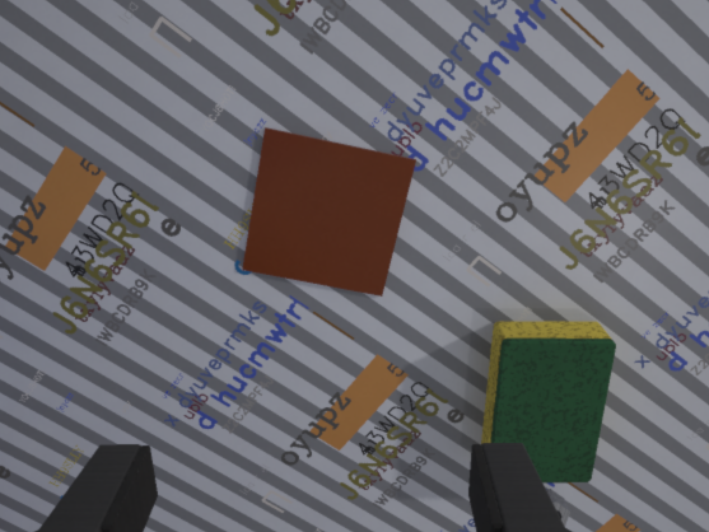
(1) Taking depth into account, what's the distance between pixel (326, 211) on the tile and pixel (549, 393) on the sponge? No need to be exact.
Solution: 7 inches
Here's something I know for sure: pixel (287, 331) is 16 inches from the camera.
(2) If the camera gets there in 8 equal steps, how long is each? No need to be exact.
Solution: 2 inches
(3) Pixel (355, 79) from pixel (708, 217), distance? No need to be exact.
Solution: 9 inches
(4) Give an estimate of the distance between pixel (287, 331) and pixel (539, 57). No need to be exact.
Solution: 9 inches
